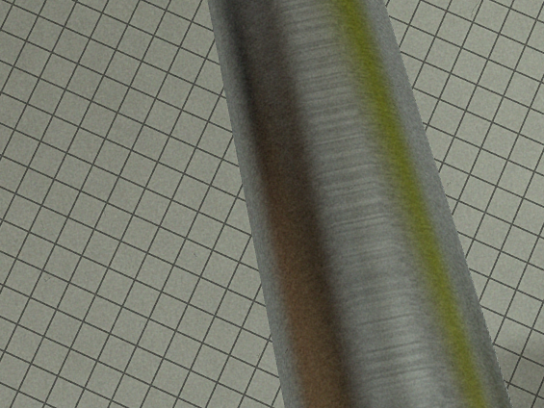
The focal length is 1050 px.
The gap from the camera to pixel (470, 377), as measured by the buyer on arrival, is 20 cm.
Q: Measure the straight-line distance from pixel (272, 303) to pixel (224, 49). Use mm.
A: 71
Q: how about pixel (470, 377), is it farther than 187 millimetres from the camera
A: Yes.
